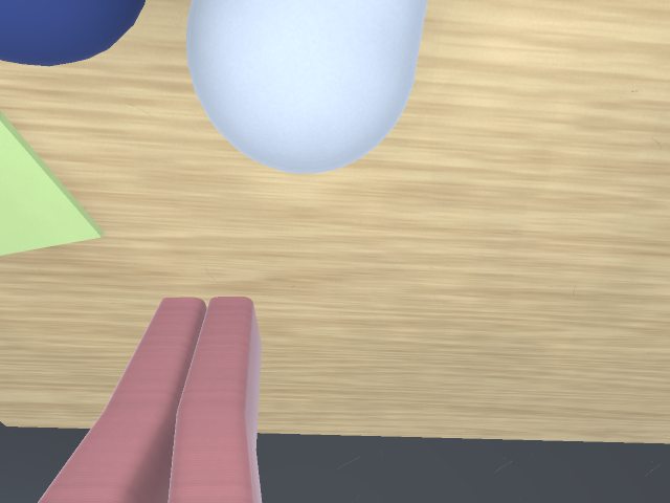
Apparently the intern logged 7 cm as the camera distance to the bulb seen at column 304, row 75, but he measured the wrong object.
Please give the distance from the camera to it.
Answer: 8.1 cm.
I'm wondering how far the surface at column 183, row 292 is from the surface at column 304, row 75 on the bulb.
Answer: About 16.7 cm apart.
